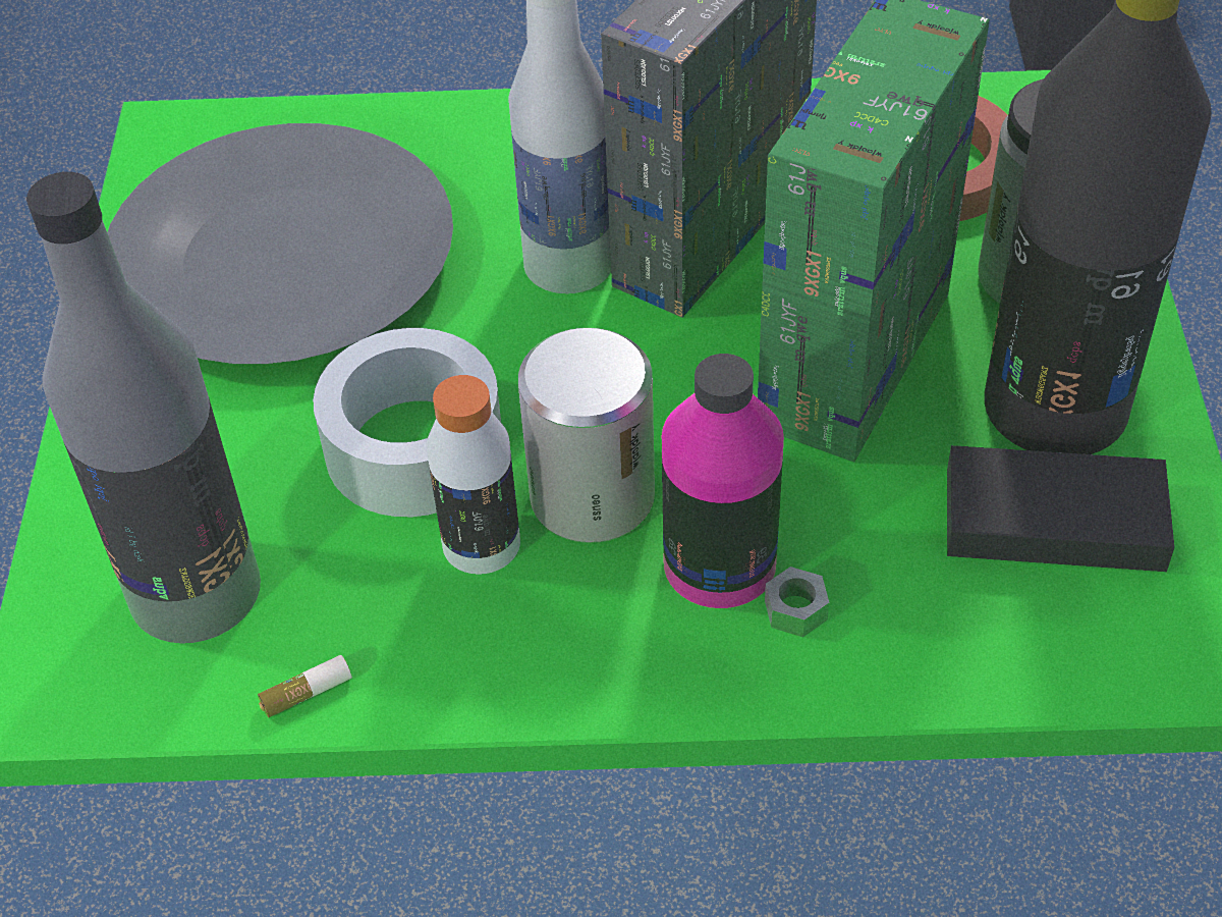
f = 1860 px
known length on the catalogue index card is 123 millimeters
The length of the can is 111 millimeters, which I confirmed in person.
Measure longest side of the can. 111 millimeters
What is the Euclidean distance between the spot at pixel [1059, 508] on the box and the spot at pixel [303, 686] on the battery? about 385 millimeters
